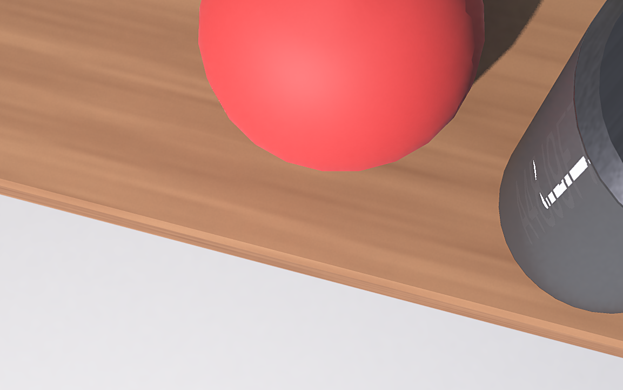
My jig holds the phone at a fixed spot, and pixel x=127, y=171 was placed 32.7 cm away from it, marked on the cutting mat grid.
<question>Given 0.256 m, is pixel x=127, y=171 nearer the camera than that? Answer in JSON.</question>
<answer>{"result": false}</answer>
